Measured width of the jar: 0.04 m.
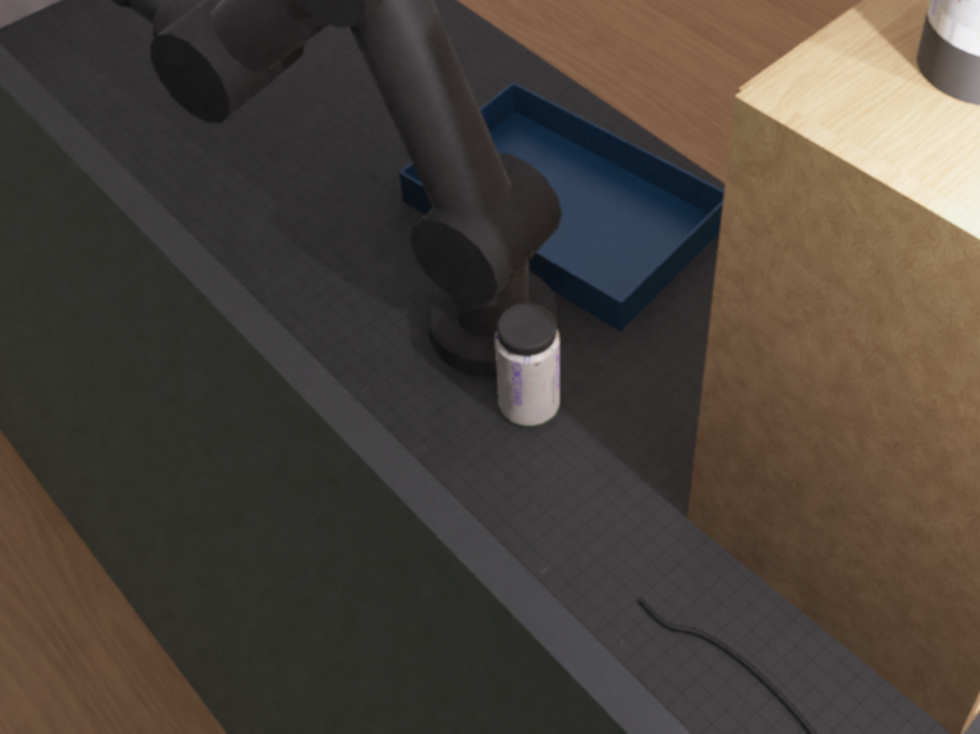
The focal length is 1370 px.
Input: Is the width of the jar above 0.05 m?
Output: No.
